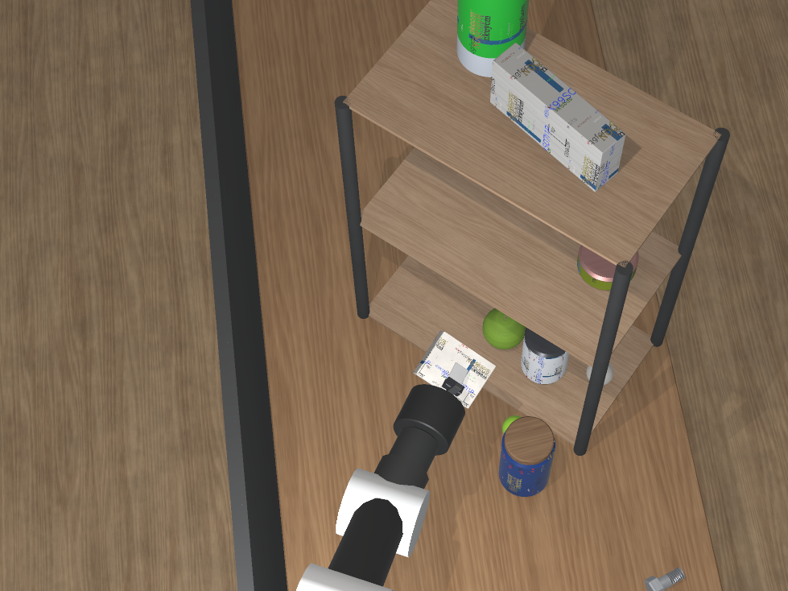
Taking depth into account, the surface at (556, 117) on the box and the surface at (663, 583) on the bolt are 0.79 metres apart.
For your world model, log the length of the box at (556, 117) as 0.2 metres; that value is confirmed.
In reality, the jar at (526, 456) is 0.08 metres wide.
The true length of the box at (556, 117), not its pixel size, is 0.2 metres.
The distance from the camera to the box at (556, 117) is 1.75 metres.
